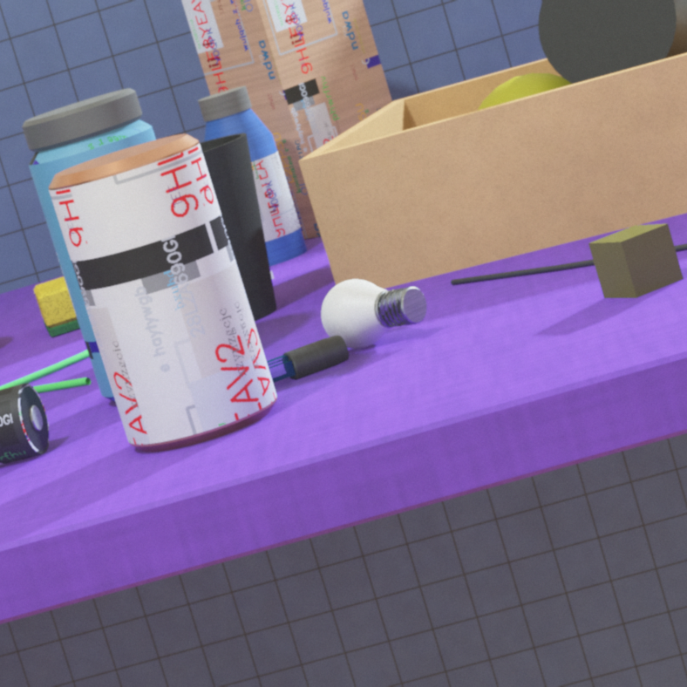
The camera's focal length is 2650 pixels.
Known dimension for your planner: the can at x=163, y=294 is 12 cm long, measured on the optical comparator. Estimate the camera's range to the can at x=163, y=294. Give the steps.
Actual size ~ 12.0 cm (as stated)
Opposite edges: (119, 151), (210, 439)
Size in the image = sqrt((210 - 119)**2 + (439 - 151)**2) = 302 px
Distance from the camera = focal length * actual size / size in the image = 2650 * 12.0 / 302 = 105.3 cm
